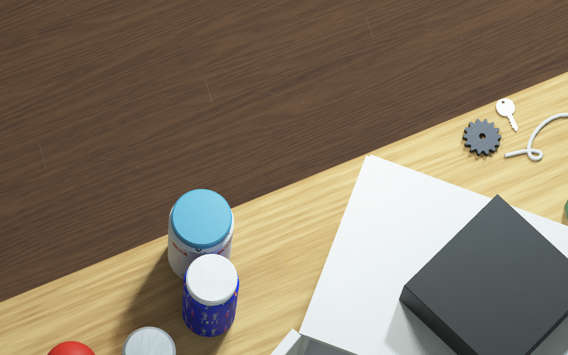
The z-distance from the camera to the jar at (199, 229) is 2.61 meters.
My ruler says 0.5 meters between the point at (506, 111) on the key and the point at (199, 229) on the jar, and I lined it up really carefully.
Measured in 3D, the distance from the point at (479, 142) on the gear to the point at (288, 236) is 0.29 meters.
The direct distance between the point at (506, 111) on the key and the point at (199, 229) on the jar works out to 0.5 meters.
